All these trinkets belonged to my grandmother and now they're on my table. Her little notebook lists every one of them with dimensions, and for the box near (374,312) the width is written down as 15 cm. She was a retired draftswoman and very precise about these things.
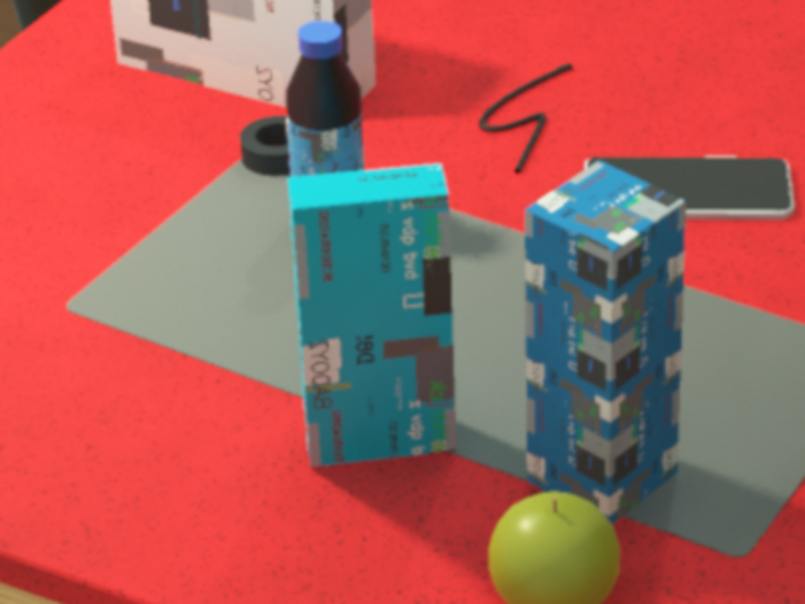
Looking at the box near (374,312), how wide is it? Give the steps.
Actual size = 15.0 cm (from the question)
So the width is 15.0 cm.
